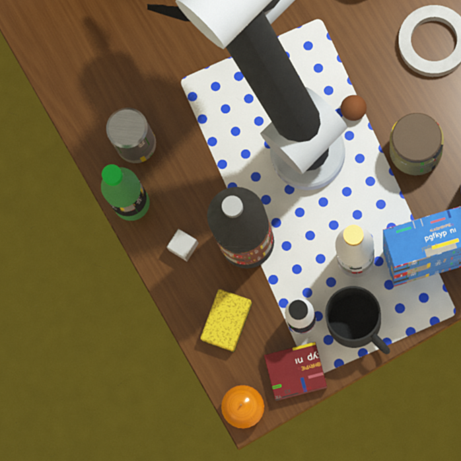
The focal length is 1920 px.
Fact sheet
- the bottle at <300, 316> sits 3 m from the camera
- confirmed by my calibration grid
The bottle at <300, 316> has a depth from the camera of 3 m.
